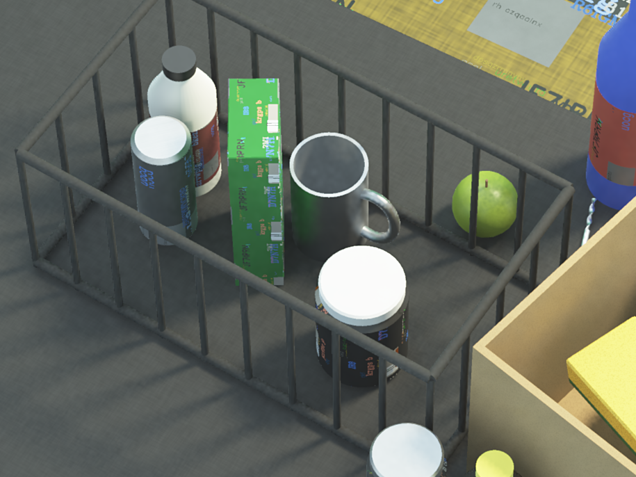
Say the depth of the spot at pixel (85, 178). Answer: Roughly 2.86 meters.
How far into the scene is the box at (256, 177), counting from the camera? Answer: That's 2.65 meters.
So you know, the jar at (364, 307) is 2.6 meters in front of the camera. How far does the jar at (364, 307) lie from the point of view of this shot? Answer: That's 2.6 meters.
